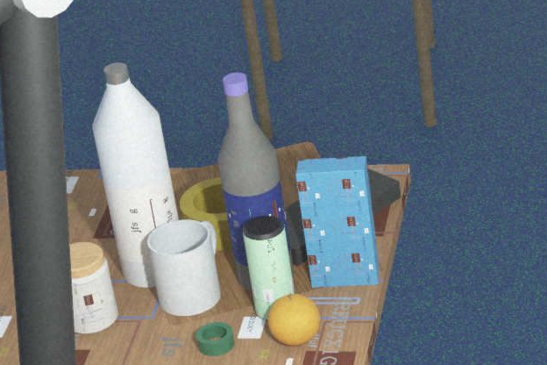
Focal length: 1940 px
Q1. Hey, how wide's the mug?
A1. Around 0.3 feet, I'd say.

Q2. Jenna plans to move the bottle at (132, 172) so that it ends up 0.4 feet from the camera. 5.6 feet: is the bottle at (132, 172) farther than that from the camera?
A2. Yep.

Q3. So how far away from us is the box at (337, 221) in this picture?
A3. I'd say 8.2 feet.

